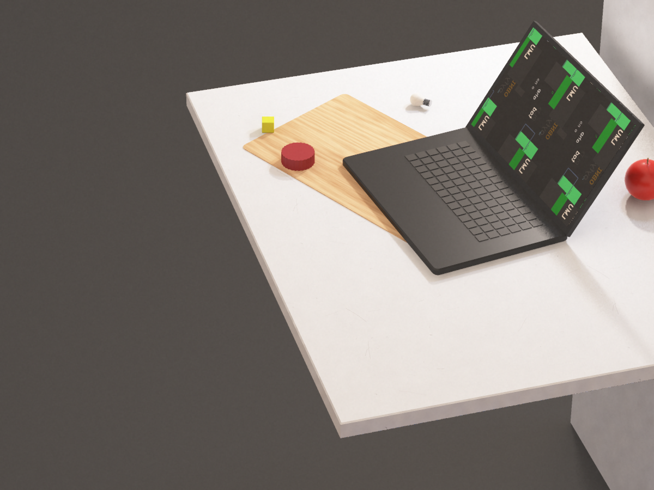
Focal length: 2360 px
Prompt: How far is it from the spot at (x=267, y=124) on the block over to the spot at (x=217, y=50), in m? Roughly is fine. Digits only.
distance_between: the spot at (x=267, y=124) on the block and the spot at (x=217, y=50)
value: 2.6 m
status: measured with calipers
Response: 2.6

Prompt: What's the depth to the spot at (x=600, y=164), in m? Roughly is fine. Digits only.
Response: 4.6

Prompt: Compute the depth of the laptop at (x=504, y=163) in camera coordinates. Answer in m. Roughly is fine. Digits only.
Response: 4.8

